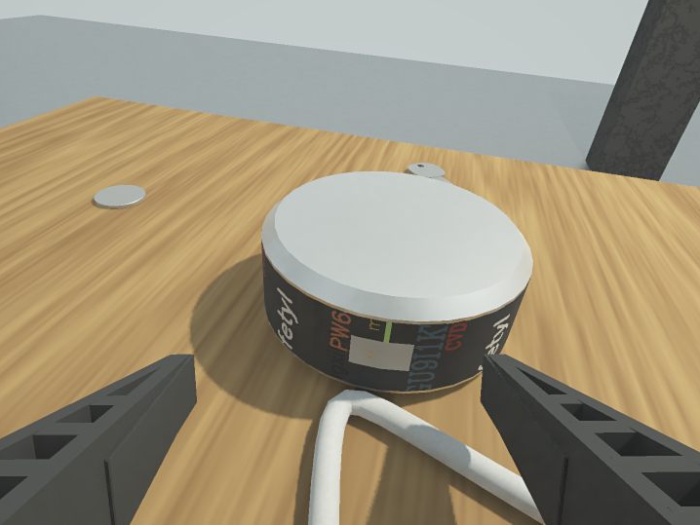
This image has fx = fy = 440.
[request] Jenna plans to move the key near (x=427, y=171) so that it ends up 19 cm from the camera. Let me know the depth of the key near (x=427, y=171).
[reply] ~25.6 cm.
